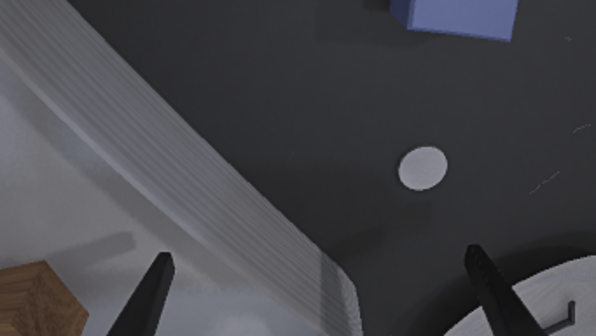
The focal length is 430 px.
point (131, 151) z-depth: 11 centimeters
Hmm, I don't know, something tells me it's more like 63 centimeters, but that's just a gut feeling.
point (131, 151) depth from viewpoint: 11 centimeters
